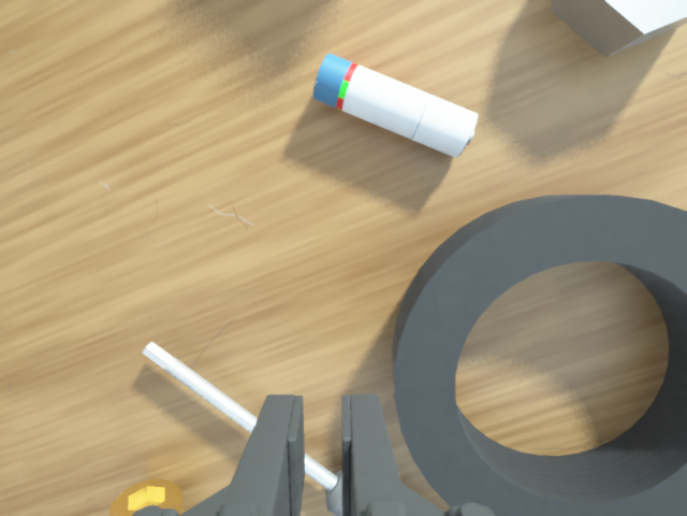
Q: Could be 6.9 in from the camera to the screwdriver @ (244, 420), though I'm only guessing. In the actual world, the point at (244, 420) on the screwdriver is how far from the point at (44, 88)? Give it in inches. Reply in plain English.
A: Straight-line distance, the point at (244, 420) on the screwdriver to the point at (44, 88): 5.4 in.
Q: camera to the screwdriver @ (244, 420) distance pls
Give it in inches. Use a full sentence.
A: Seen from the camera, the screwdriver @ (244, 420) lies at a depth of 5.9 in.
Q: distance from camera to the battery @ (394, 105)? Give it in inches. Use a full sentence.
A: The battery @ (394, 105) sits 5 in from the camera.
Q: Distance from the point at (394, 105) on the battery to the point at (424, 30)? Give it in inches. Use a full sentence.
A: A string stretched from the point at (394, 105) on the battery to the point at (424, 30) would measure 1.2 in.
